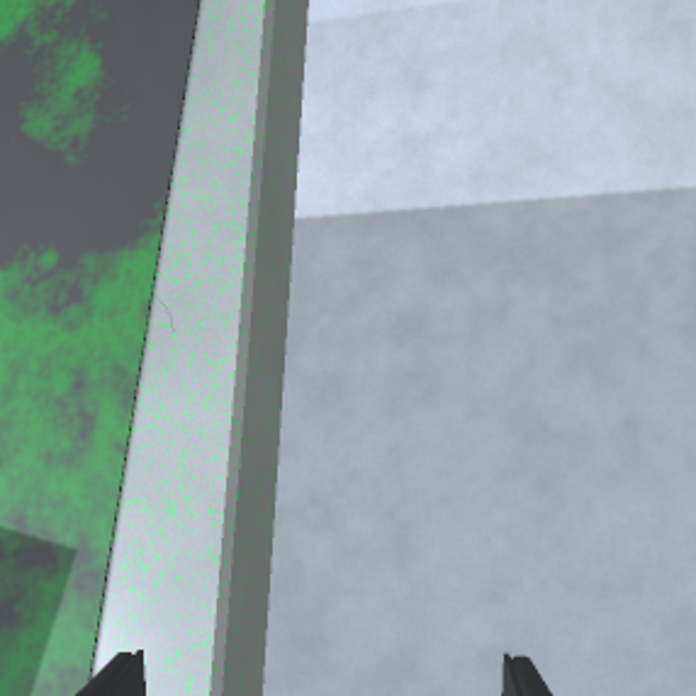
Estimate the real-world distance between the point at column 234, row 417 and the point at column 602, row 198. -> 814 mm.
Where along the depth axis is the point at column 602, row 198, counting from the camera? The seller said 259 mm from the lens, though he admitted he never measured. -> 897 mm.
